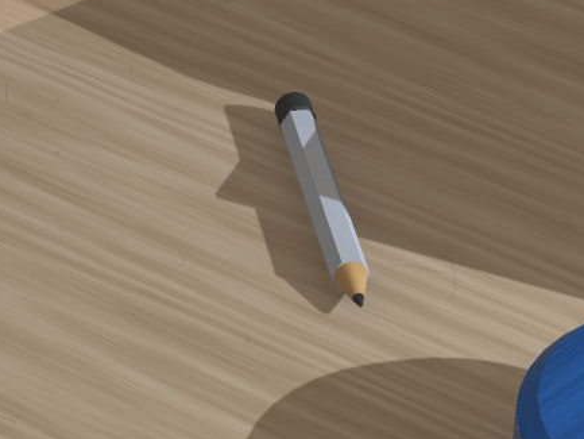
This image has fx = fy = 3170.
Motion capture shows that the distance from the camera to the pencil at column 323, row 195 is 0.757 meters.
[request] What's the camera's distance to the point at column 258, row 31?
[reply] 0.835 meters.
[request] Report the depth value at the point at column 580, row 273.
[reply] 0.751 meters.
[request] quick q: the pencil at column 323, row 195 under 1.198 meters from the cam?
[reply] Yes.
